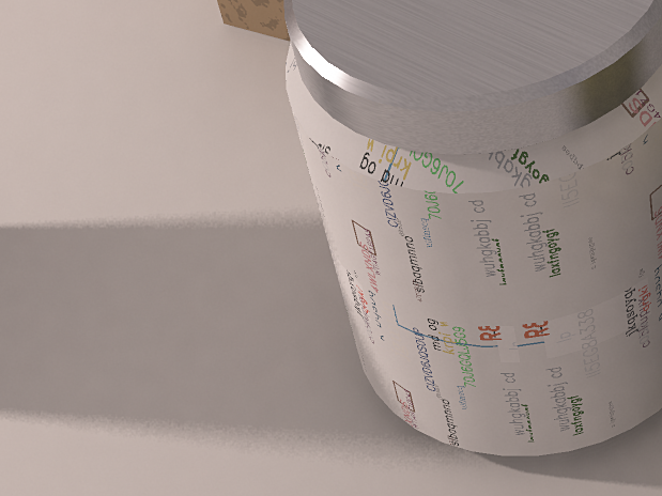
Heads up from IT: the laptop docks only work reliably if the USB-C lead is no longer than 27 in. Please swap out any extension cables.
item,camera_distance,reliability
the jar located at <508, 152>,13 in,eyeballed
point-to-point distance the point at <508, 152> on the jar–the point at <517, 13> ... 1 in
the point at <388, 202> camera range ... 14.4 in
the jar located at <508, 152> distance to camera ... 13.9 in
